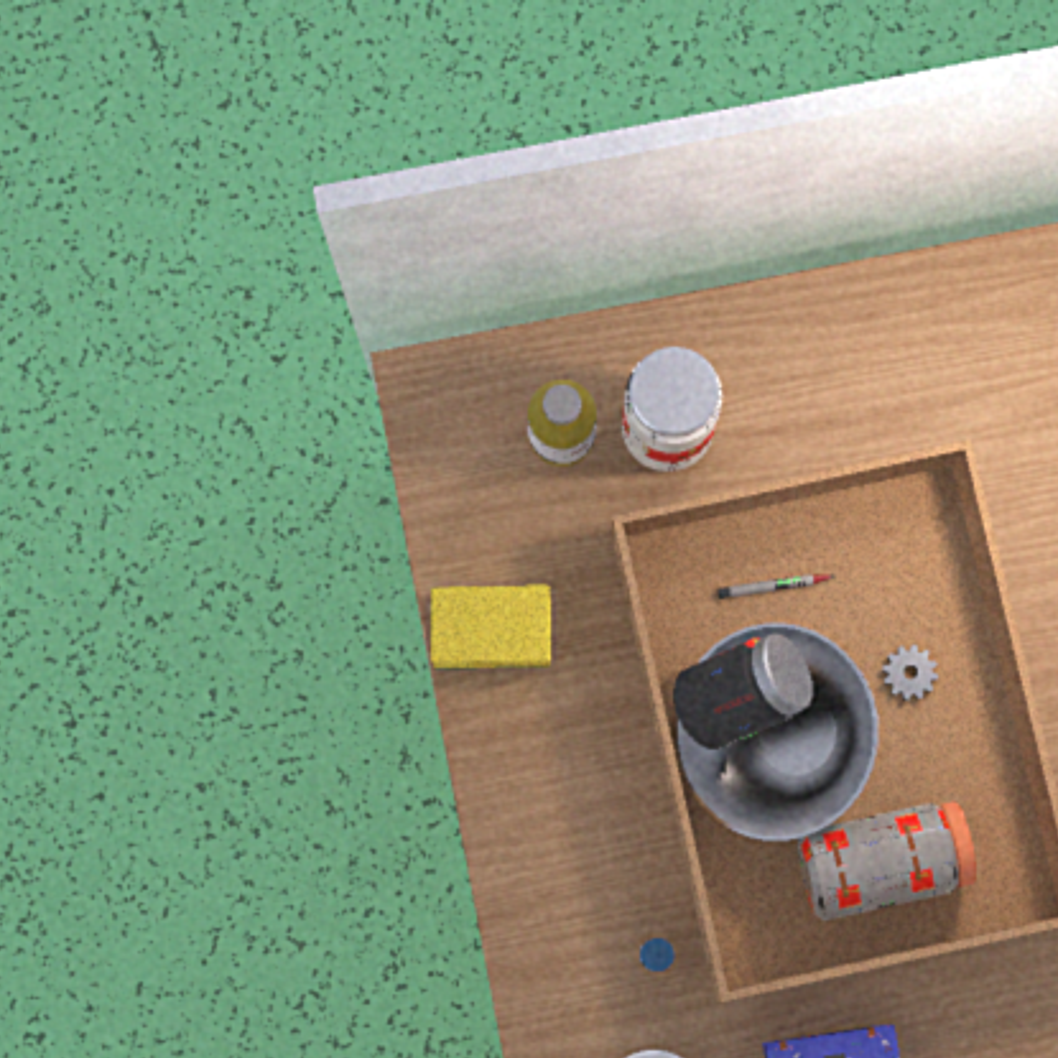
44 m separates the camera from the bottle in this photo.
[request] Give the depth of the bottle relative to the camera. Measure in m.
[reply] I think there's been a mix-up: it looks like 2.1 m, not 44 m.
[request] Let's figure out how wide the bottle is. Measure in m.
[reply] ~0.05 m
